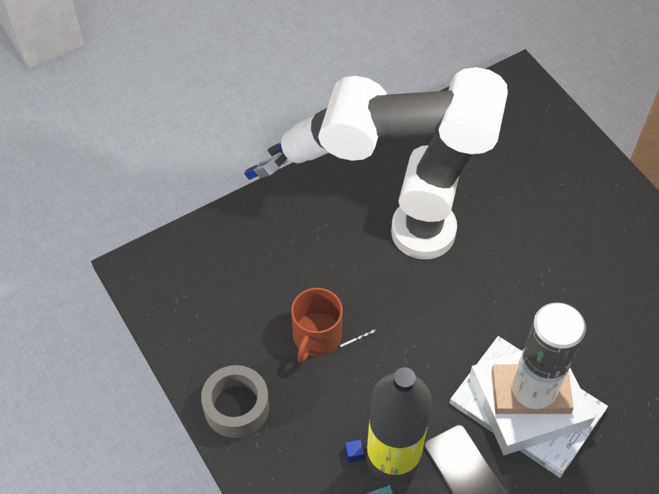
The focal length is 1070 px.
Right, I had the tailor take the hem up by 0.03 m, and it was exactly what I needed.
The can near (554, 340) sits 1.52 m from the camera.
